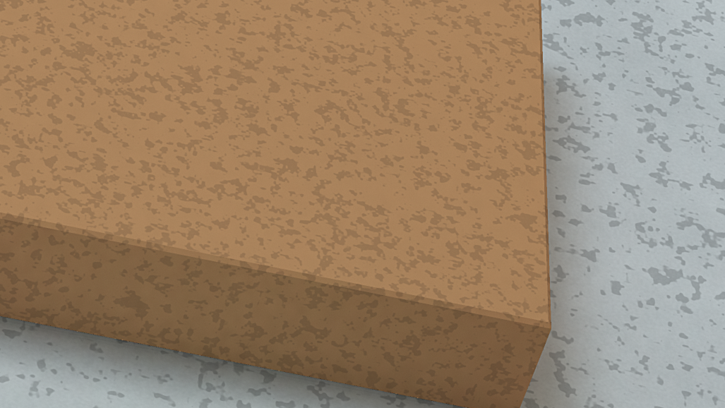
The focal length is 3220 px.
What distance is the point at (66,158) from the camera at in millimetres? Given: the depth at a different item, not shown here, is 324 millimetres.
610 millimetres
